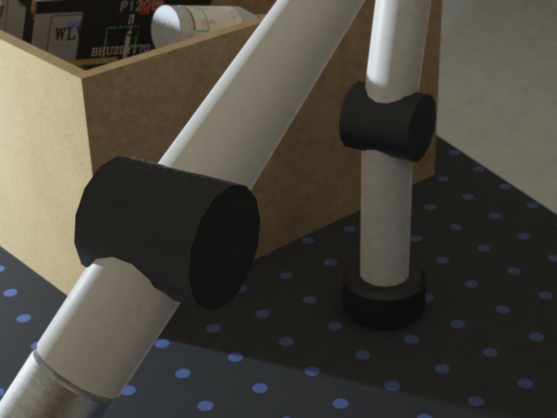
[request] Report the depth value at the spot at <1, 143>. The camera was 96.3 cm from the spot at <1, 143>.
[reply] 96.3 cm.
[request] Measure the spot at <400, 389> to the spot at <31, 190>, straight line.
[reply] 35.6 cm.
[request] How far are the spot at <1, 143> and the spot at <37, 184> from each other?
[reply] 5.8 cm.
